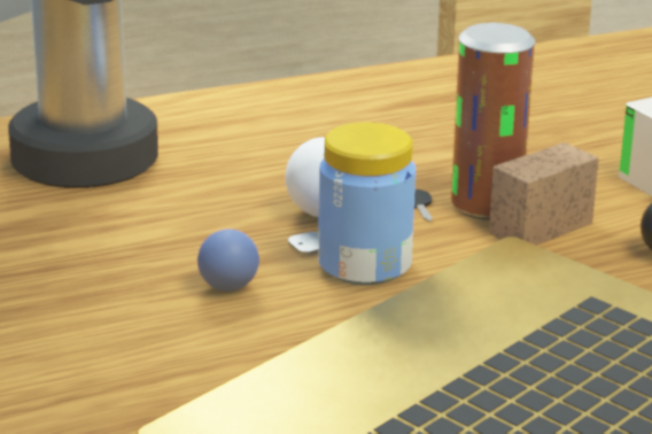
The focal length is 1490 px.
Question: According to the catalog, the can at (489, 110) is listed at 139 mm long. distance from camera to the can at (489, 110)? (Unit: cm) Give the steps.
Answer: Physical size = 13.9 cm (from the question)
Endpoints: (483, 218), (498, 23)
Size in the image = √((498 - 483)² + (218 - 23)²) = 196 px
Depth = focal length · physical size / size in the image = 1490 · 13.9 / 196 = 105.7 cm
